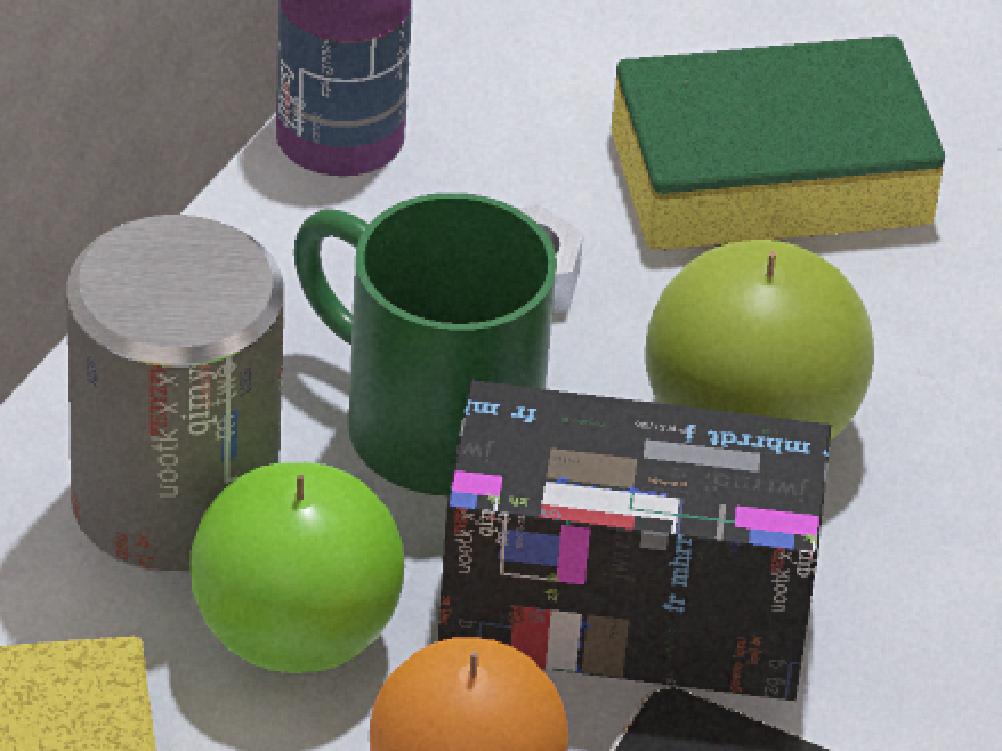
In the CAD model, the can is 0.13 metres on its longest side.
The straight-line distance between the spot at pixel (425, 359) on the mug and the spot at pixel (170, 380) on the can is 0.11 metres.
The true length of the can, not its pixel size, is 0.13 metres.
